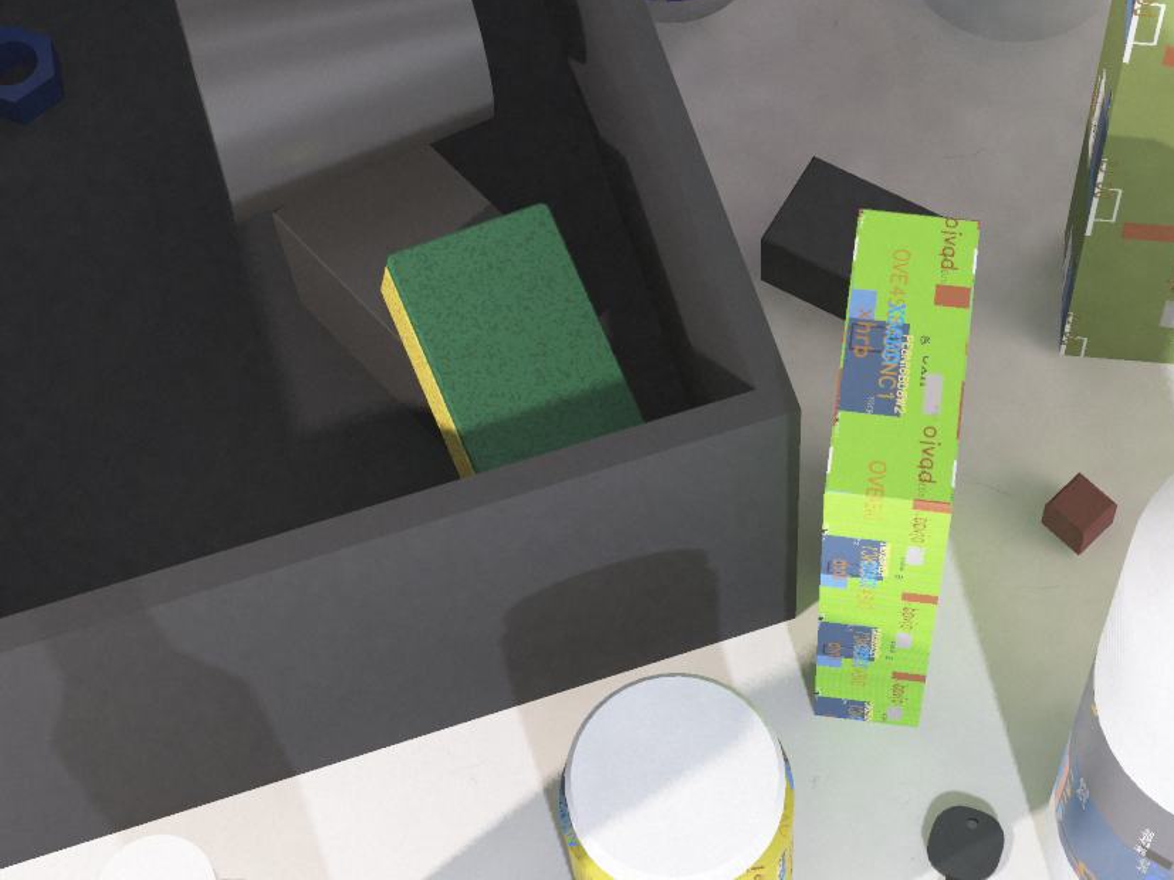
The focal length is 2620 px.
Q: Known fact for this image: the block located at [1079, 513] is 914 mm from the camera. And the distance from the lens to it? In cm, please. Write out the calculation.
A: Depth ≈ 91.4 cm (your figure)
No estimate is needed, so the answer is 91.4 cm.
